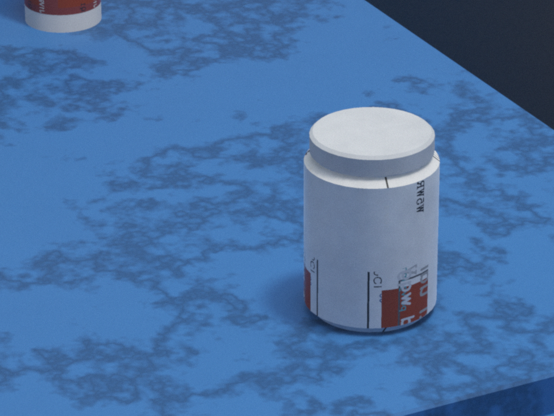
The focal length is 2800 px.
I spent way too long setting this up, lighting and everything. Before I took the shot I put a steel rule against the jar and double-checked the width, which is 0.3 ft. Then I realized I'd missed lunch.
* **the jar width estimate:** 0.3 ft
